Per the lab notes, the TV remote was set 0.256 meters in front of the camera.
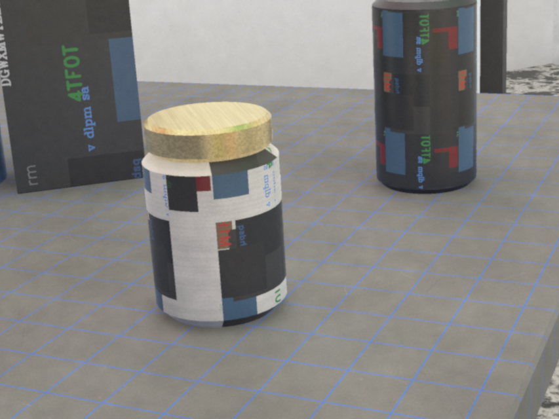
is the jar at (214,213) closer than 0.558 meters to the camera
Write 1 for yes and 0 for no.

1

